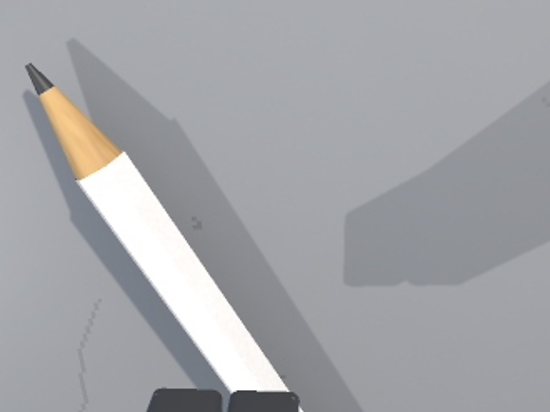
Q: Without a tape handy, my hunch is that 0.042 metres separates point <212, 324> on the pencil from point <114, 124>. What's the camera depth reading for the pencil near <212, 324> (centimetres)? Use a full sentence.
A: The depth at the pencil near <212, 324> is 10 cm.
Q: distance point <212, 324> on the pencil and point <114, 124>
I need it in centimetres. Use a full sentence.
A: Between point <212, 324> on the pencil and point <114, 124>, the distance is 3.5 cm.
